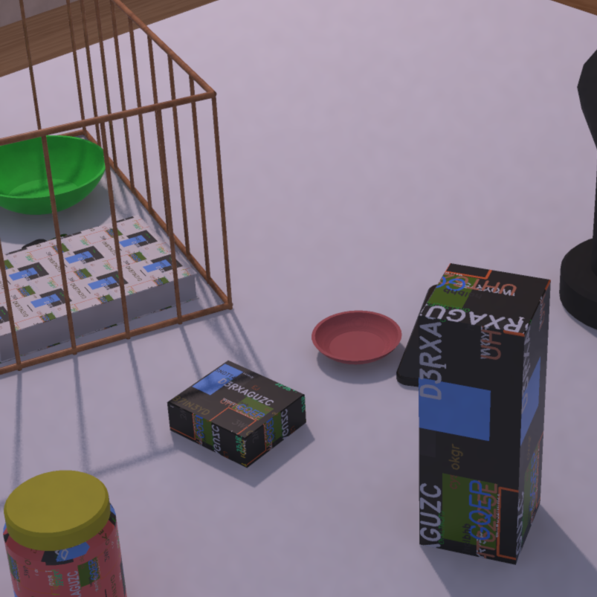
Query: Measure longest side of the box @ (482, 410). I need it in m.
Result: about 0.211 metres
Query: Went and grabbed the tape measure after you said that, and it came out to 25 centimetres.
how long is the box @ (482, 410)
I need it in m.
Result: 0.25 metres
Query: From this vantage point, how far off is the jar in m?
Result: about 1.167 metres
